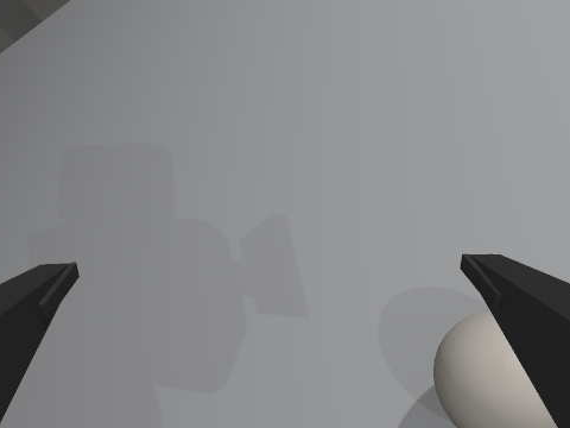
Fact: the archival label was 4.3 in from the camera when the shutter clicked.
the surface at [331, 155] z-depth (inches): 12.4
